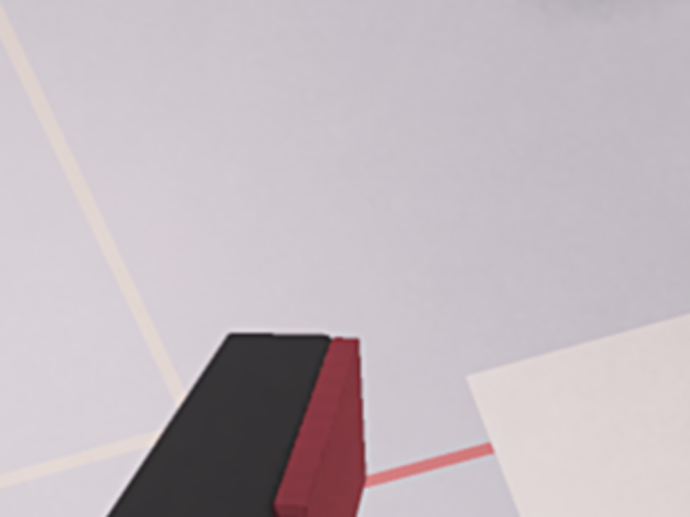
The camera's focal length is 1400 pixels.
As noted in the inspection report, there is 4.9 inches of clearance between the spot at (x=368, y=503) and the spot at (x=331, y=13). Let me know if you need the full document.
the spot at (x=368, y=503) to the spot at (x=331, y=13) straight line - 4.9 inches
